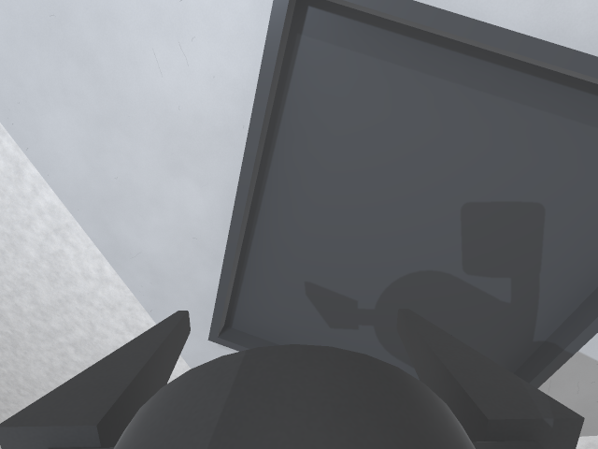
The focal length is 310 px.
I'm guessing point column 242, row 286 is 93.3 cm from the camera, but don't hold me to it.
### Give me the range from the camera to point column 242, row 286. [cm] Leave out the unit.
24.9

